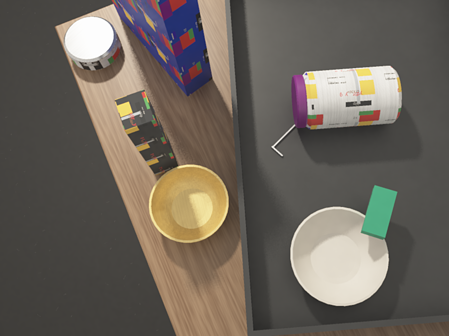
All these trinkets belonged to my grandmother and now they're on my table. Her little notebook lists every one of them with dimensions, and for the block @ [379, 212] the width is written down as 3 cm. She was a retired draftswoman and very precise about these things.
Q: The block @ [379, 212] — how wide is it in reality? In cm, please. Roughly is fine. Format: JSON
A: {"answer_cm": 3}
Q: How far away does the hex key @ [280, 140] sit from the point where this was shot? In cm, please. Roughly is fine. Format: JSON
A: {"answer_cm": 74}
